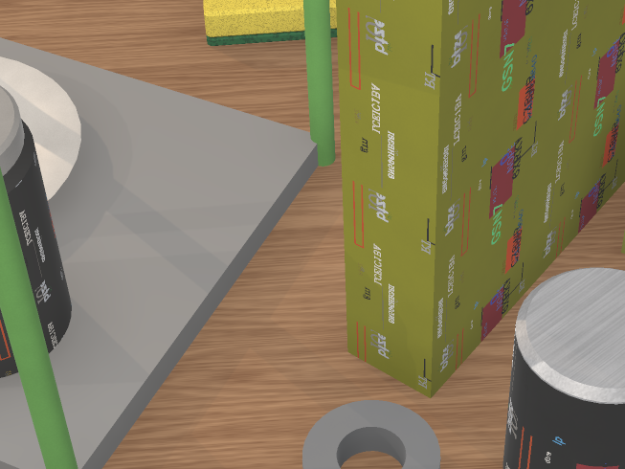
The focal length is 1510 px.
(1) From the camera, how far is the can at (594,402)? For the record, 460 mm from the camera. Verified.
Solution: The stated value is 460 mm.
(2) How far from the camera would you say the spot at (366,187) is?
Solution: It's 511 mm away.
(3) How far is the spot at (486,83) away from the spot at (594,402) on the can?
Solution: I get 107 mm.
